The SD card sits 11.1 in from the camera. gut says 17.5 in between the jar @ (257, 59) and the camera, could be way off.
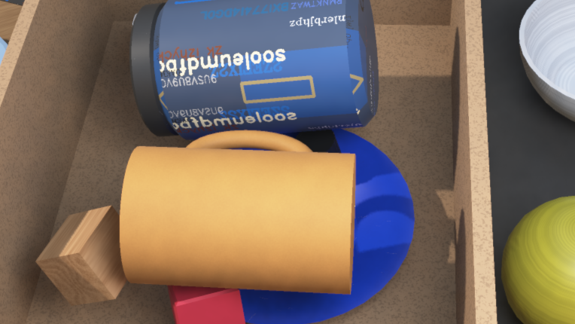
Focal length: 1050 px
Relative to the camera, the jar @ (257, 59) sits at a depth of 22.7 in.
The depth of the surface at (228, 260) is 19.7 in.
